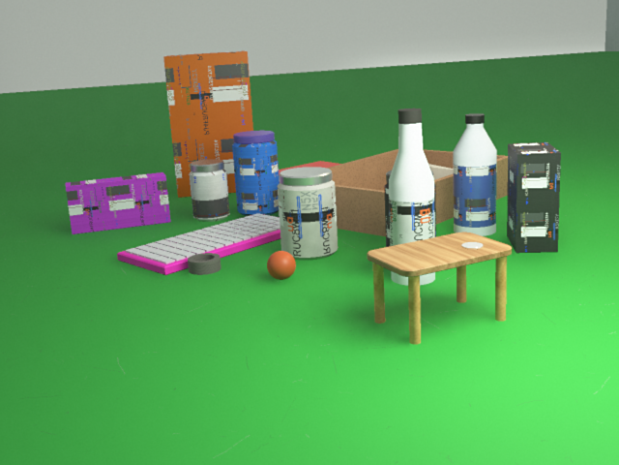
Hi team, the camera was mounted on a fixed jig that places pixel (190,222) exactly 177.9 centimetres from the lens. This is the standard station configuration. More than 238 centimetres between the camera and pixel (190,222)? no
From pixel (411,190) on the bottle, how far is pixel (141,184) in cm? about 75.5 centimetres
